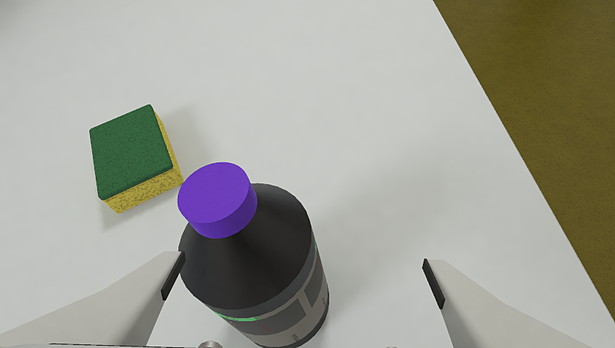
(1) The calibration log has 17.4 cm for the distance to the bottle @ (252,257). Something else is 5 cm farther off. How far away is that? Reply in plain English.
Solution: That comes to 22.4 cm.
